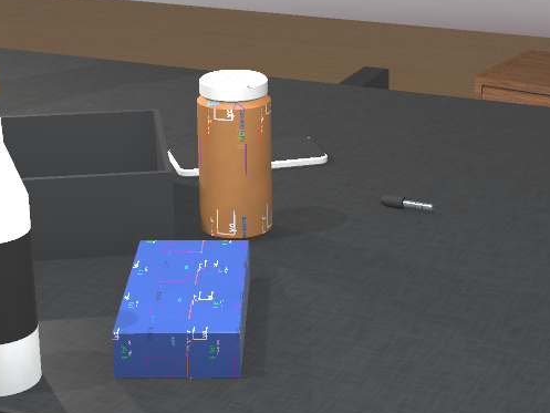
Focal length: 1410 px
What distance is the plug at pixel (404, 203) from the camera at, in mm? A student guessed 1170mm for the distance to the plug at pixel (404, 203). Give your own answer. Maybe 1345mm.
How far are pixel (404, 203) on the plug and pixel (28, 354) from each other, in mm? They're about 465mm apart.
